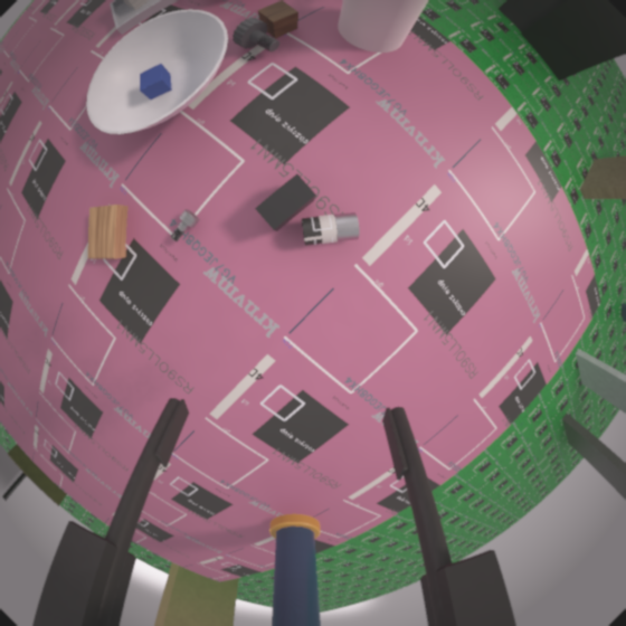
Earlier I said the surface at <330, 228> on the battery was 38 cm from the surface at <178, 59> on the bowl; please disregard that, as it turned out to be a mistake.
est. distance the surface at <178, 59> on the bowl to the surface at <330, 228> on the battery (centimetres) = 28
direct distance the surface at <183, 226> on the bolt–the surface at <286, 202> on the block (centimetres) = 10.5
